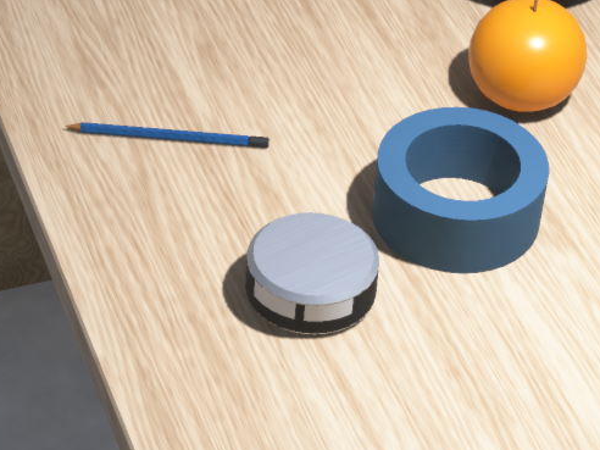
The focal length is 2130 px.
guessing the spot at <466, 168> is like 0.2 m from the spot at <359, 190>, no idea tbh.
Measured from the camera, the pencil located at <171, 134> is 1.49 m away.
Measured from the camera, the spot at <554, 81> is 1.49 m away.
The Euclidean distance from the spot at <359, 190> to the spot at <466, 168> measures 0.08 m.
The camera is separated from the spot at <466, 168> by 1.47 m.
